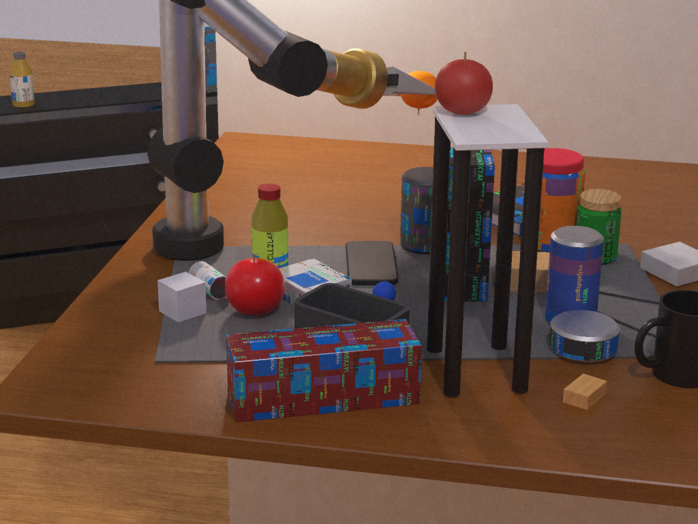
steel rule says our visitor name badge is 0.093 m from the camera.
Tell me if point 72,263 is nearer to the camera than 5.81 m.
yes
